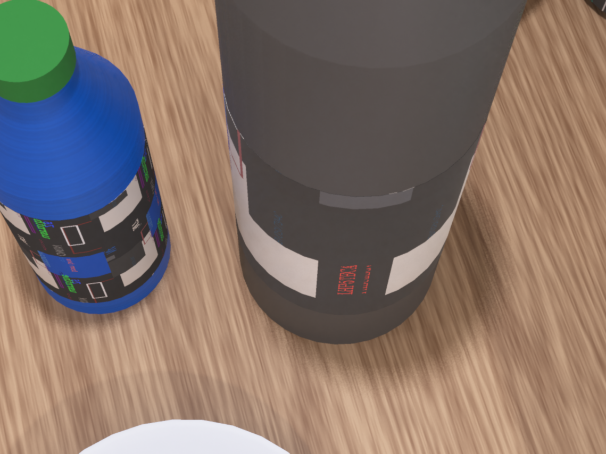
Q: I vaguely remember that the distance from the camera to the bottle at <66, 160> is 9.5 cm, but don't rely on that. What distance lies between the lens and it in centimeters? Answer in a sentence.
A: Along the camera's viewing axis, the bottle at <66, 160> is 38.6 cm out.
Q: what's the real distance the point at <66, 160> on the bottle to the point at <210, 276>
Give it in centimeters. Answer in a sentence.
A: The point at <66, 160> on the bottle and the point at <210, 276> are 14.1 cm apart.
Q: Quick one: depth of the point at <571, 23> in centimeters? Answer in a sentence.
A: Relative to the camera, the point at <571, 23> sits at a depth of 56.8 cm.
